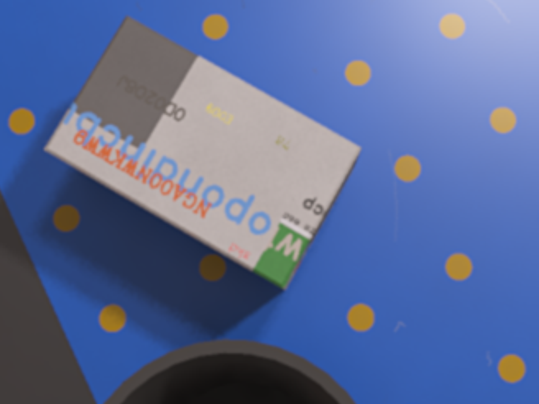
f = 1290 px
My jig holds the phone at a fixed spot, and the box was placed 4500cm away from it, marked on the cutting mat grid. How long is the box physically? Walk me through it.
4500cm can't be right, so I'll go by the picture.
Depth ≈ 32.8 cm
Endpoints: (86, 81), (324, 219)
Size in the image = √((324 - 86)² + (219 - 81)²) = 275 px
Physical size = depth · size in the image / focal length = 32.8 · 275 / 1290 = 7.0 cm
